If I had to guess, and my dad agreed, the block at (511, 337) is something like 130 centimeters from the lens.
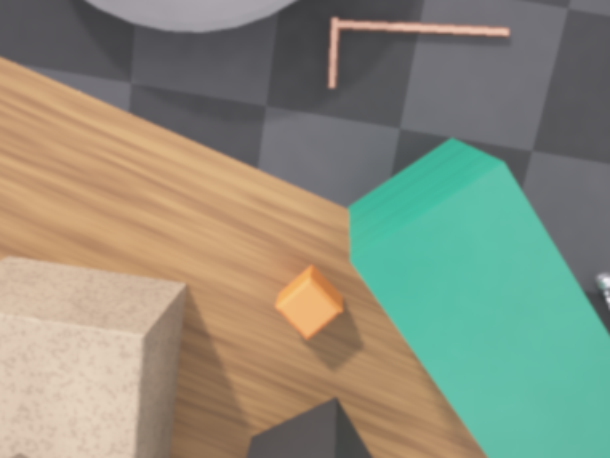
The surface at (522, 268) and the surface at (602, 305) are 11 centimeters apart.
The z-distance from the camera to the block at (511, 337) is 17 centimeters.
